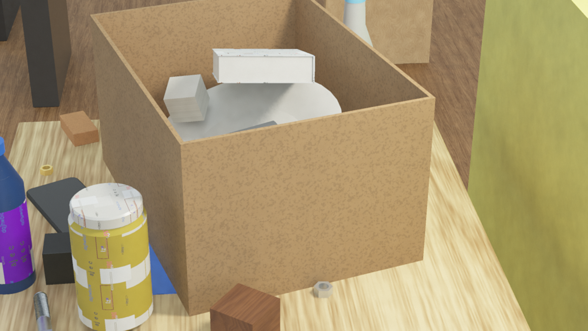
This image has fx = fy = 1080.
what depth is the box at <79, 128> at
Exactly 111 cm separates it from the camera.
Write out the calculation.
Distance from the camera = 111.0 cm (given)
So the depth is 111.0 cm.
